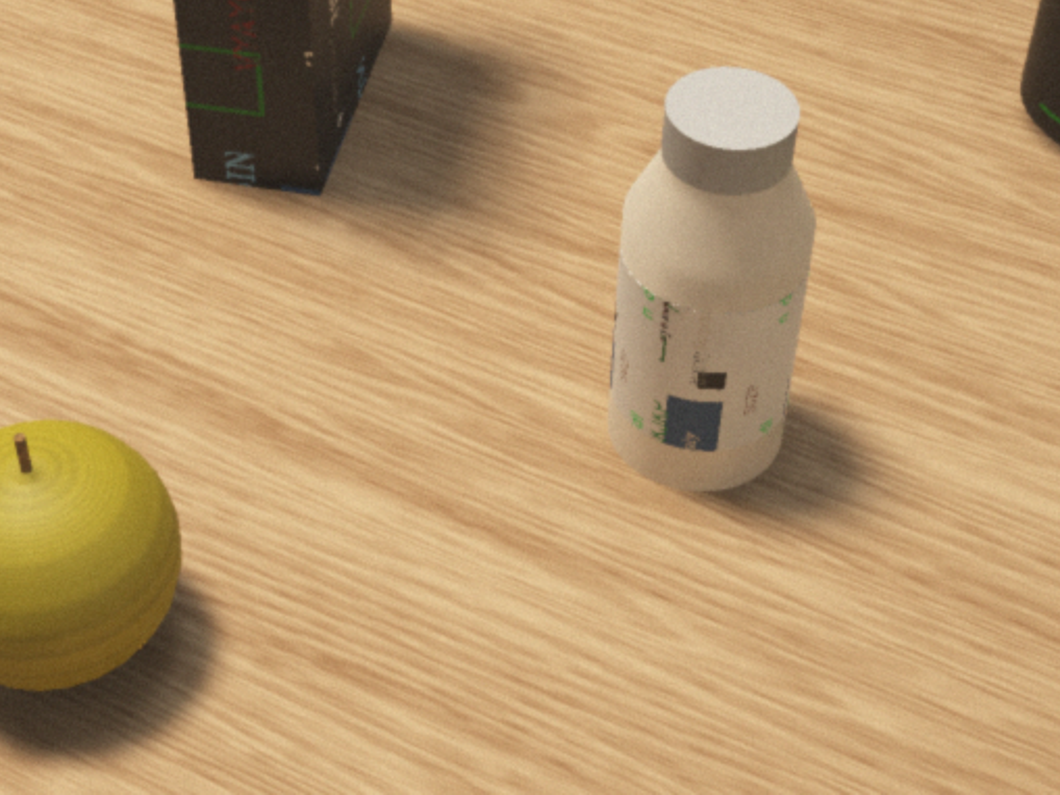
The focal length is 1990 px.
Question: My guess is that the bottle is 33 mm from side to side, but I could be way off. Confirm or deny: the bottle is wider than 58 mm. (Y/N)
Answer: N

